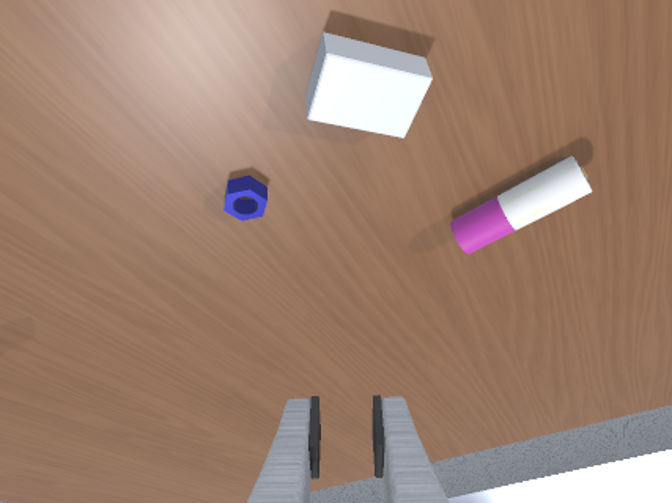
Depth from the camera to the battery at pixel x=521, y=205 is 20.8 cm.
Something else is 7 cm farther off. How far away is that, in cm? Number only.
27.8
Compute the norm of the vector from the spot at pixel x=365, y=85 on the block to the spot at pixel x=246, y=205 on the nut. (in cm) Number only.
7.5
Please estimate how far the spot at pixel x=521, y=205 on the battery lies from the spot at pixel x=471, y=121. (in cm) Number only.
4.3
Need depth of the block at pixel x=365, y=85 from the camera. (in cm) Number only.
15.9
